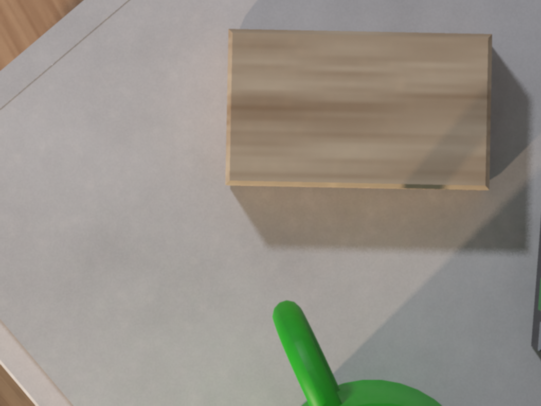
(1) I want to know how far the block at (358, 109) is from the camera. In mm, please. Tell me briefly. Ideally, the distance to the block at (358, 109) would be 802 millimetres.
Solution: That's 882 millimetres.
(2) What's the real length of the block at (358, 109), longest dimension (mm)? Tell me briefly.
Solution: Maybe 91 millimetres.
